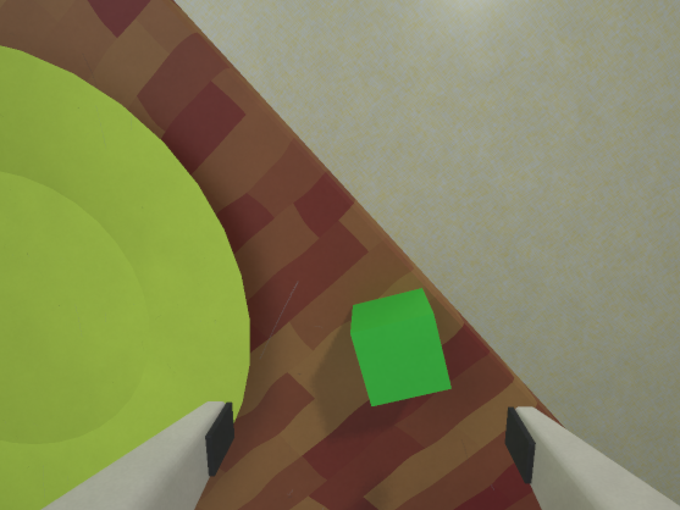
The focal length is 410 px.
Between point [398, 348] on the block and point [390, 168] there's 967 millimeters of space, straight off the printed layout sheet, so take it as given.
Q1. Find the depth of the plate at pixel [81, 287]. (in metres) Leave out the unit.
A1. 0.221

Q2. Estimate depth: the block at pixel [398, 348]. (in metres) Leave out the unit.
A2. 0.182

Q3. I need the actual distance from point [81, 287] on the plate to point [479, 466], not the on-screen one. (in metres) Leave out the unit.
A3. 0.241

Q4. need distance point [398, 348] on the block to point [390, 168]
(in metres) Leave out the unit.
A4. 0.967

